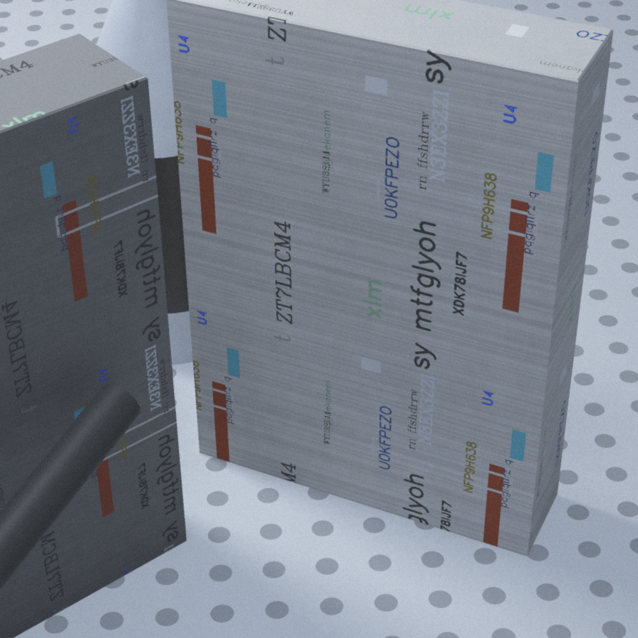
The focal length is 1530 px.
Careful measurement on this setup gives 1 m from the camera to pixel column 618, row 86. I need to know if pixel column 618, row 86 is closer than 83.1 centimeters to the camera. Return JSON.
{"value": false}
